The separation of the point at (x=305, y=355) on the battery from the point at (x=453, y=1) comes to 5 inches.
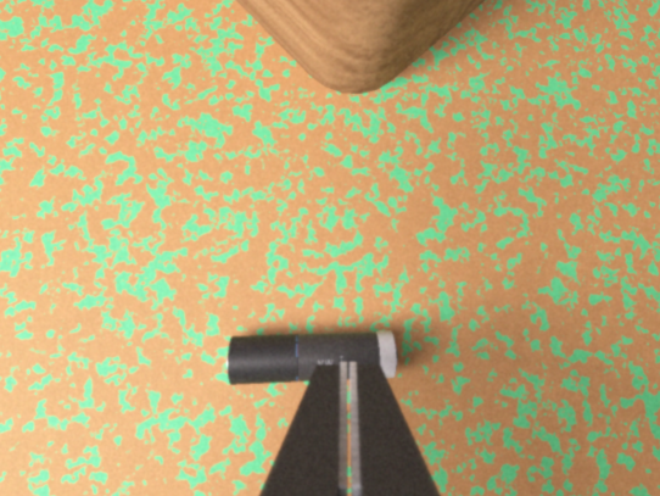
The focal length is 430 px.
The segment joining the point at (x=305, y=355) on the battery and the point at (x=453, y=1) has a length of 5 inches.
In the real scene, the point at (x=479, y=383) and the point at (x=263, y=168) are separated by 4 inches, point to point.
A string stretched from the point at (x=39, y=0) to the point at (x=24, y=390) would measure 5 inches.
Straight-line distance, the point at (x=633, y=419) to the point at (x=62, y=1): 10 inches.
